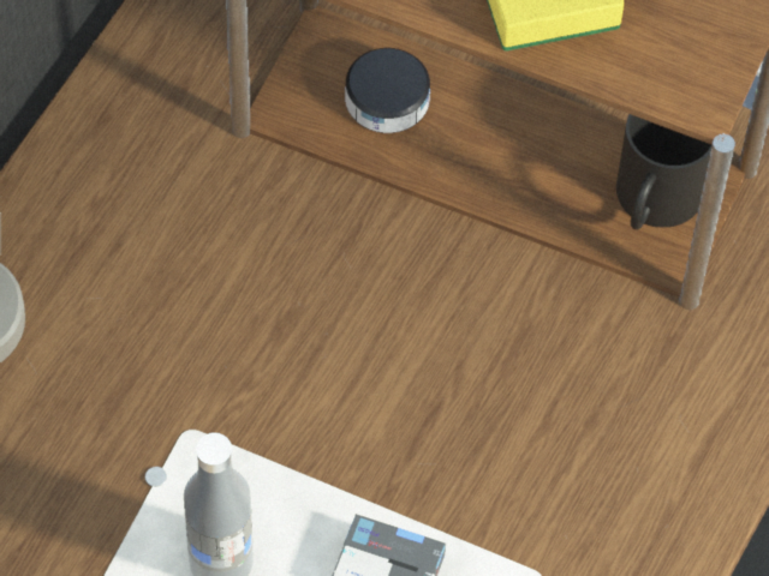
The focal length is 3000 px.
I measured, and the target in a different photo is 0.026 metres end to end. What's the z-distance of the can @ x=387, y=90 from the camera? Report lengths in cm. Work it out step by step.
Real size ≈ 8.4 cm
Edge pixels: (345, 90), (429, 90)
Apparent size = 429 - 345 = 84 px
Depth = focal length · real size / apparent size = 3000 · 8.4 / 84 = 300.0 cm
